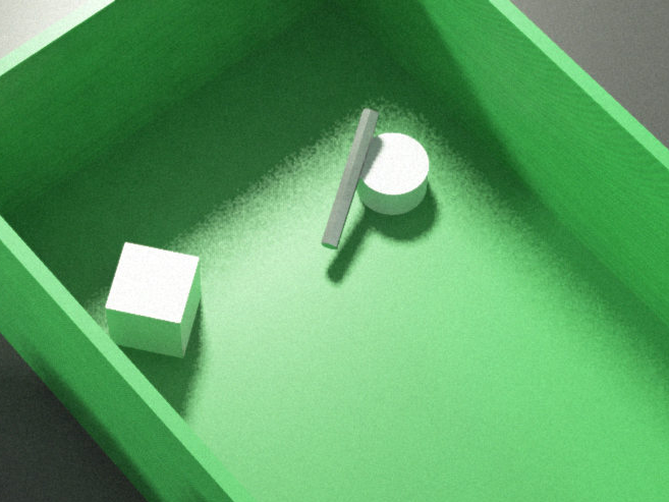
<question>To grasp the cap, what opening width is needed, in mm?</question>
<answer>33</answer>
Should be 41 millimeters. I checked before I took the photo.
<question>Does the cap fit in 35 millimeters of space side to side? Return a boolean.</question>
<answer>false</answer>
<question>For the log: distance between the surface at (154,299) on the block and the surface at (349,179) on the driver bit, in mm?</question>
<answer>151</answer>
